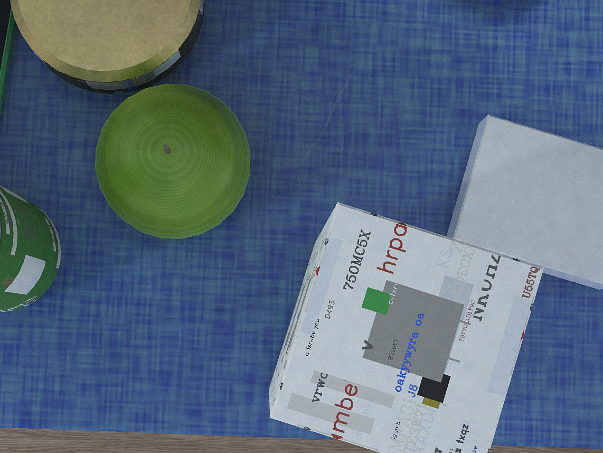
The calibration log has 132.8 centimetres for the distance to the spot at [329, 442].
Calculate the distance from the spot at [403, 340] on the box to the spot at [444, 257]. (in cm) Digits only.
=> 2.6
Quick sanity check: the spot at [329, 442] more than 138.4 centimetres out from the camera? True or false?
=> false
